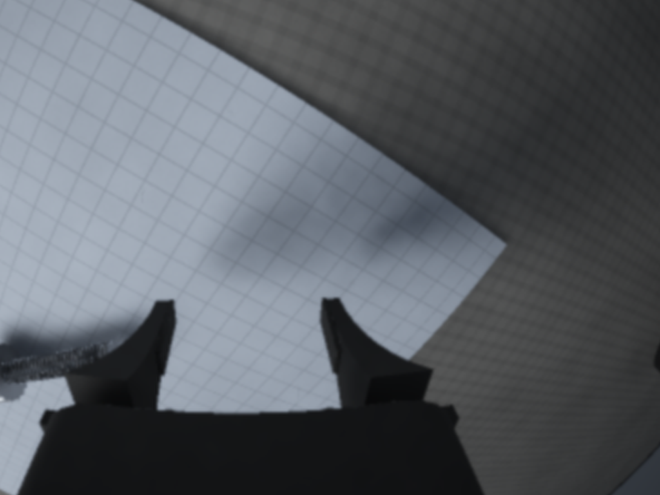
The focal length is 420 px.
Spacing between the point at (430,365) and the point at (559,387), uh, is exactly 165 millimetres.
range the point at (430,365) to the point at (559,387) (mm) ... 165
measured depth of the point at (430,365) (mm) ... 285
